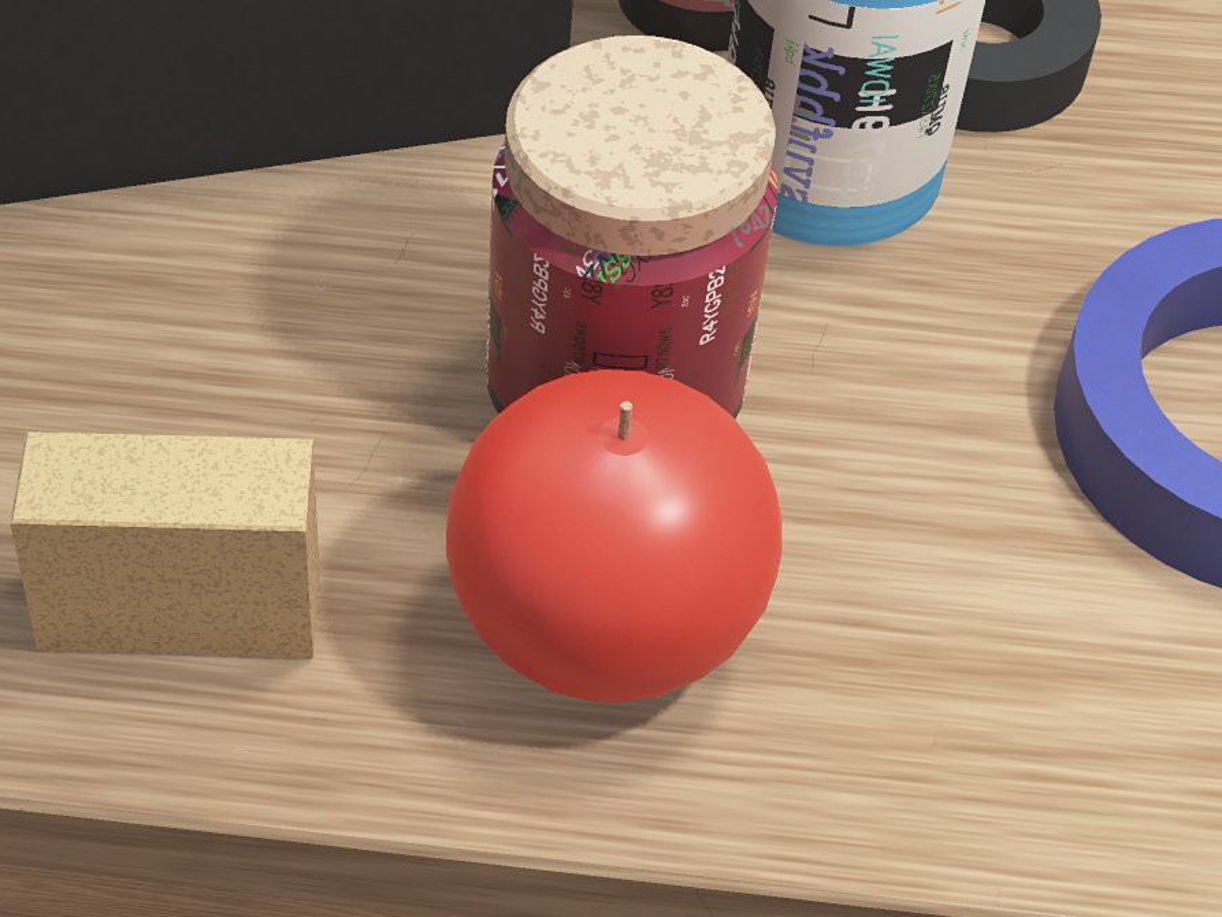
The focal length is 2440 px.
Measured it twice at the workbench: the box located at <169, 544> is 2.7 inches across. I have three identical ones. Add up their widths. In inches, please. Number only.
8.1
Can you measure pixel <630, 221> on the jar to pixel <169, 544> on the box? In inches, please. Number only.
4.9
